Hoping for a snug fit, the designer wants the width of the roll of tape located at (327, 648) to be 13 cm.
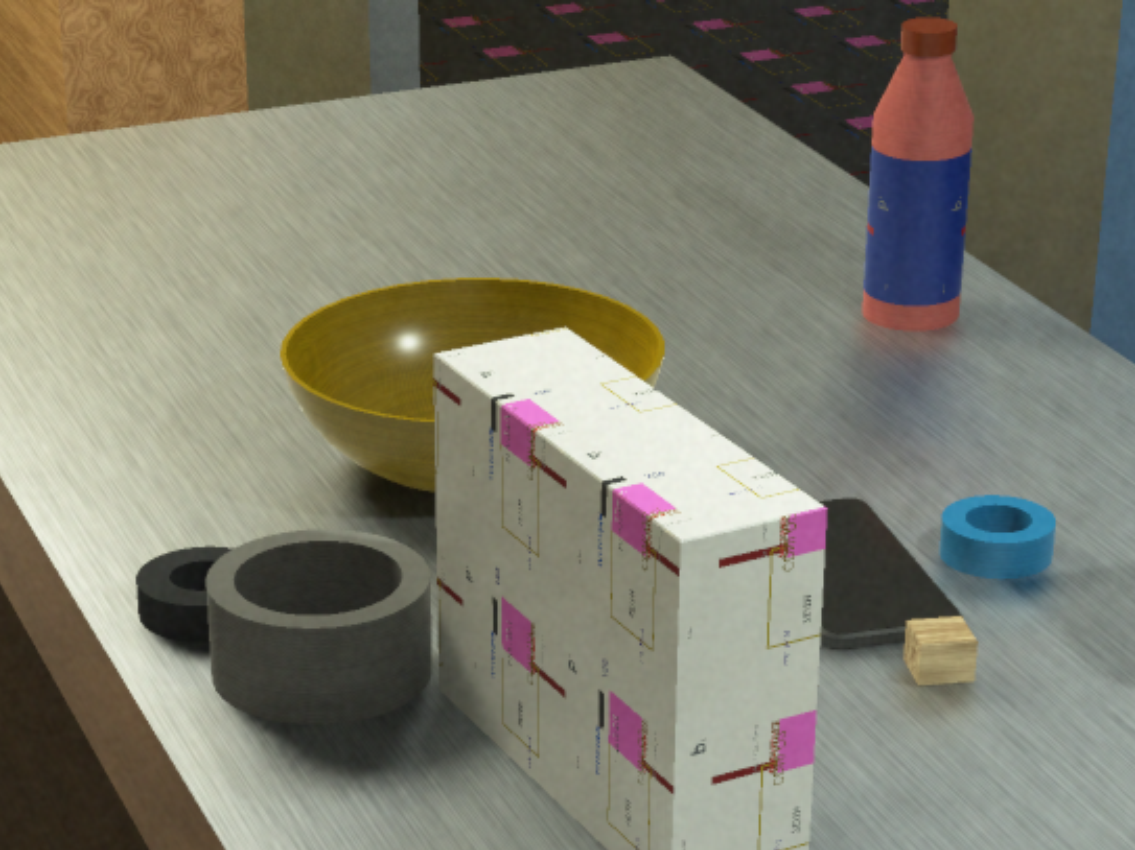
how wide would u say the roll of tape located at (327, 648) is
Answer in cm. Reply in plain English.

9.7 cm wide.

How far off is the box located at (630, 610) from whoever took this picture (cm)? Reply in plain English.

It's roughly 120 cm from the lens.

